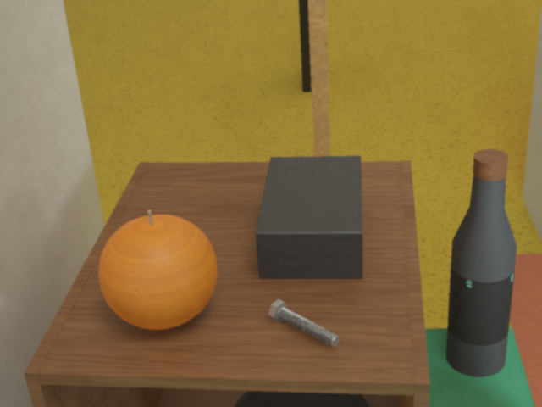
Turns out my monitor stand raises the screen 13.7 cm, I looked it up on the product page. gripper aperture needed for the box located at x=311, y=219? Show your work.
Distance ≈ 59.0 cm
Endpoints: (258, 217), (362, 217)
Apparent span = 362 − 258 = 104 px
Focal length ≈ 830 px
Actual span = distance × apparent span / focal length = 59.0 × 104 / 830 = 7.4 cm
